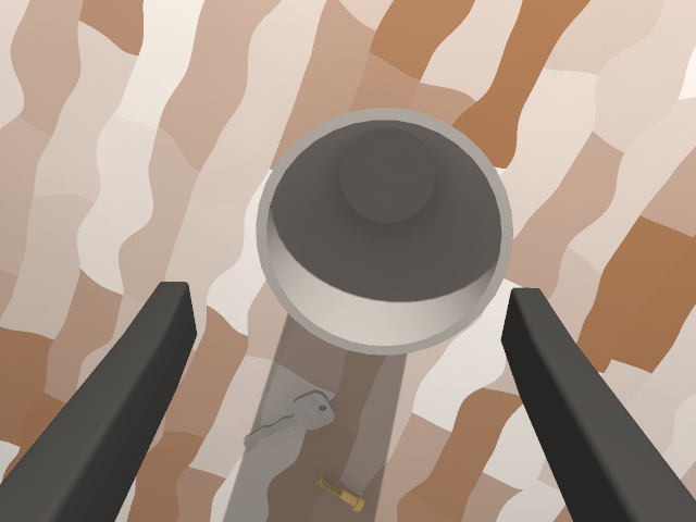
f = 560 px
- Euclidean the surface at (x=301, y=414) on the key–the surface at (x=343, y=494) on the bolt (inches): 2
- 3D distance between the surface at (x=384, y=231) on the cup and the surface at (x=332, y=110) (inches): 2.3
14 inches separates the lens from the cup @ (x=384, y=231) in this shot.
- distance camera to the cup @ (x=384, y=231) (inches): 14
